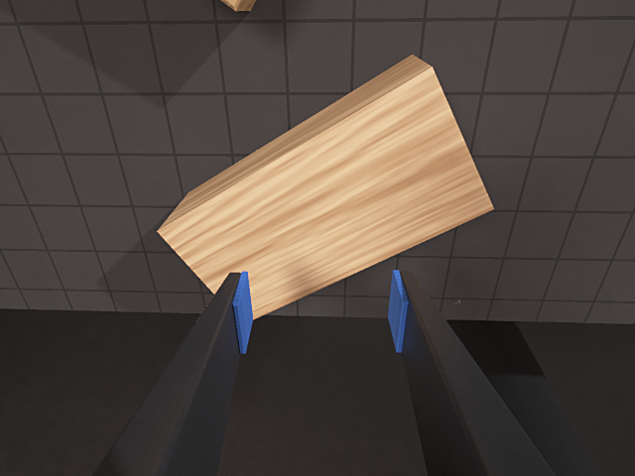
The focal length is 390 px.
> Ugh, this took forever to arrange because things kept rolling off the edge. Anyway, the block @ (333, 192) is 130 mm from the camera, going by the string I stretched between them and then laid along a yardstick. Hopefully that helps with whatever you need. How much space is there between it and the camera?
130 mm
